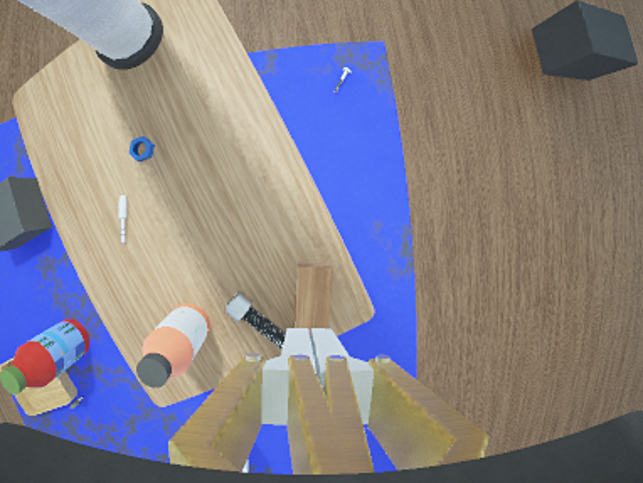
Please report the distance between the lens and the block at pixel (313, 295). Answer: ~14.7 in
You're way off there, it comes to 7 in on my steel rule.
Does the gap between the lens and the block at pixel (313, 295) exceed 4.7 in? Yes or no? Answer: yes
